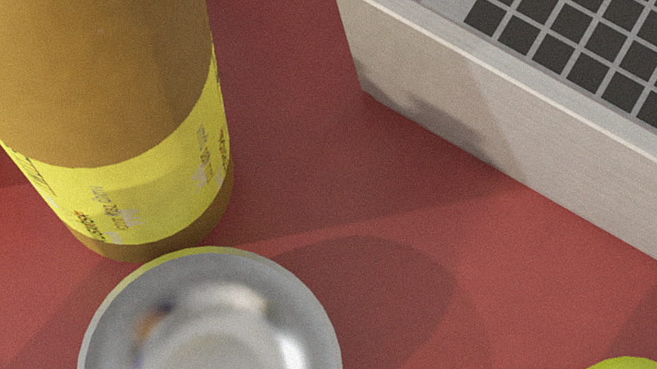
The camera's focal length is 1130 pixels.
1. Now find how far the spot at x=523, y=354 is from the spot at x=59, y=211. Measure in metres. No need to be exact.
approx 0.22m
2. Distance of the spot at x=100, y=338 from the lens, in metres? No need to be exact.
It's roughly 0.5m from the lens.
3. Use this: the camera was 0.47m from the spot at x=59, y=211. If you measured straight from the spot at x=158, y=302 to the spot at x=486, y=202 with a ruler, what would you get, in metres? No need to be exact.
It comes to 0.16m.
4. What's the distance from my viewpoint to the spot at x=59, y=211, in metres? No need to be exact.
It's 0.47m away.
